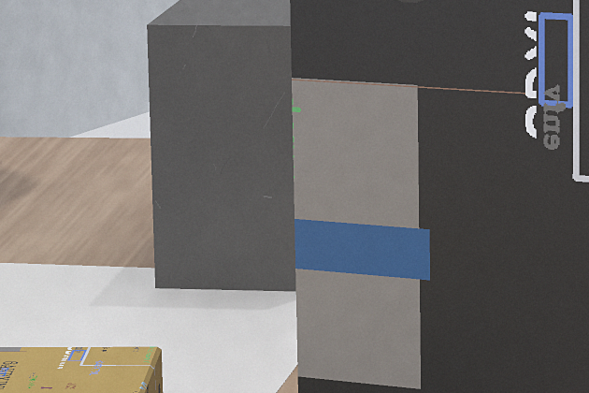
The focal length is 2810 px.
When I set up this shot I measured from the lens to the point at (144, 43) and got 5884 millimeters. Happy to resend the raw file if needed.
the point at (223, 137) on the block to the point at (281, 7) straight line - 46 millimeters
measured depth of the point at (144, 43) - 5884 millimeters
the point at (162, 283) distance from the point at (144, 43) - 5108 millimeters
